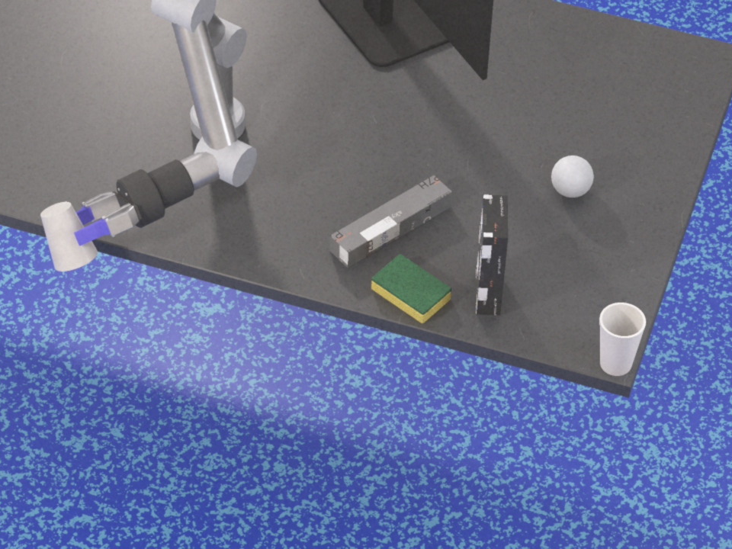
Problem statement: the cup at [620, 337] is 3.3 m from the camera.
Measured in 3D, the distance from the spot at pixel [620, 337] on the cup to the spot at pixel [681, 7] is 1.65 m.
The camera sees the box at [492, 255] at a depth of 3.34 m.
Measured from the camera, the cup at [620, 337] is 3.3 m away.
